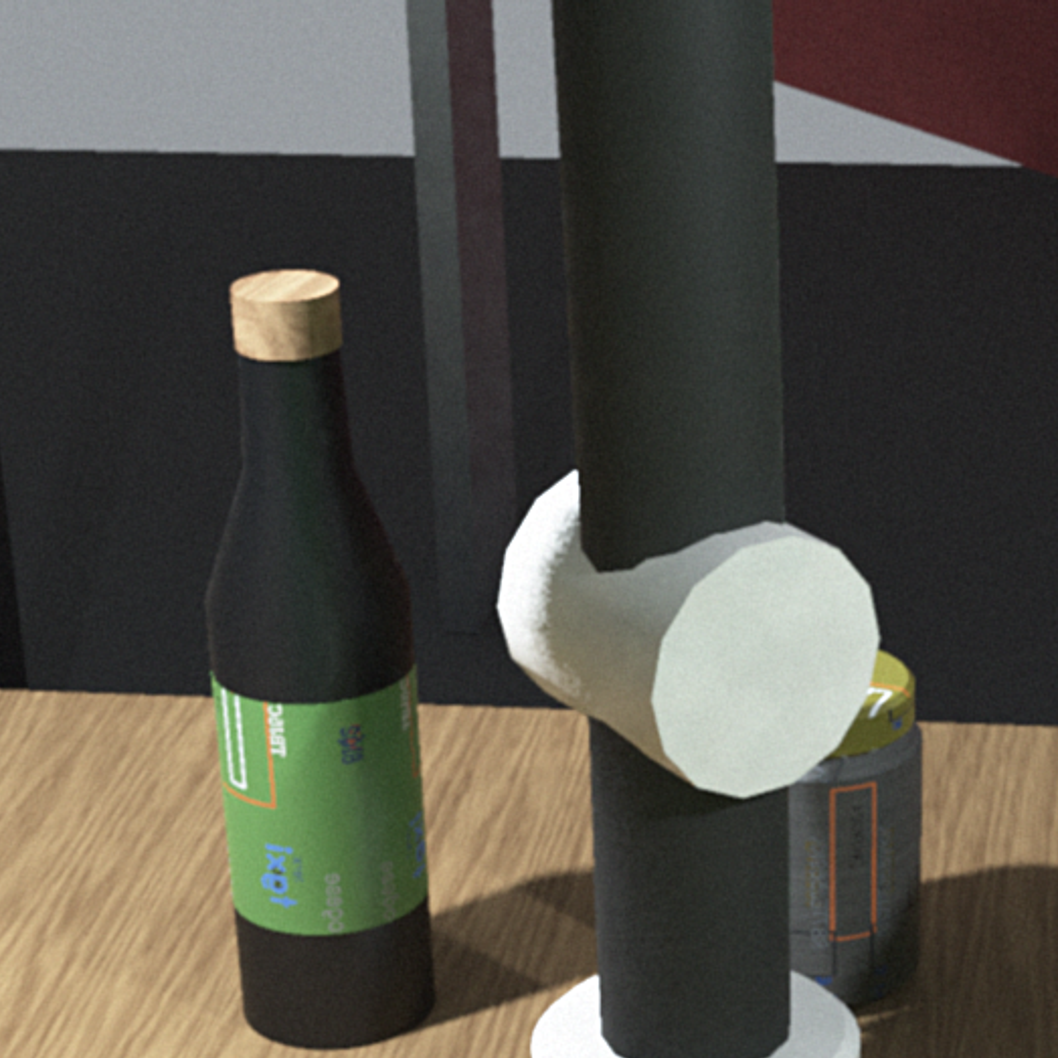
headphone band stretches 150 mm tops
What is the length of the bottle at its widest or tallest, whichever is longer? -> 236 mm
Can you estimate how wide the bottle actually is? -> 58 mm
